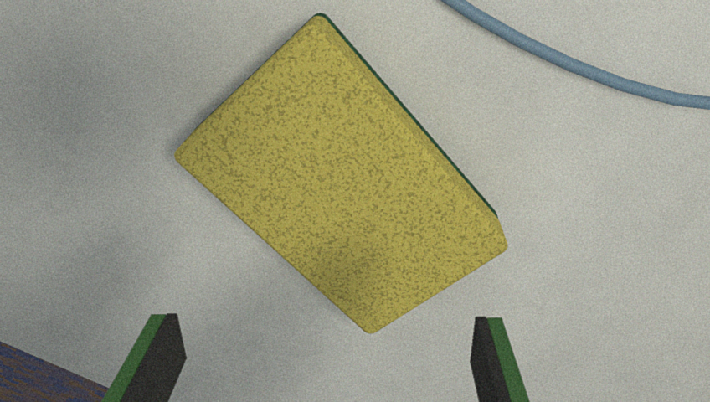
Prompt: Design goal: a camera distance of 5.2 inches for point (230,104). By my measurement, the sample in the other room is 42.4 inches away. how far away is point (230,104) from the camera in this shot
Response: roughly 7 inches

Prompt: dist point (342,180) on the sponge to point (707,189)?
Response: roughly 5.8 inches

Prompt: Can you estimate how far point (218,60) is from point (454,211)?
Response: roughly 4.1 inches

